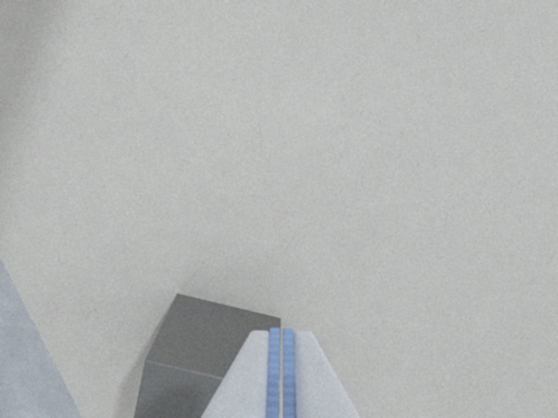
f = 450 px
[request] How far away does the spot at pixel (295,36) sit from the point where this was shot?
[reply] about 0.202 meters
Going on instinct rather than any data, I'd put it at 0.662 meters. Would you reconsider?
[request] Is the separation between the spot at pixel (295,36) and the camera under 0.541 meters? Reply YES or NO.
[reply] YES
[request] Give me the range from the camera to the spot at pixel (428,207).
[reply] about 0.226 meters
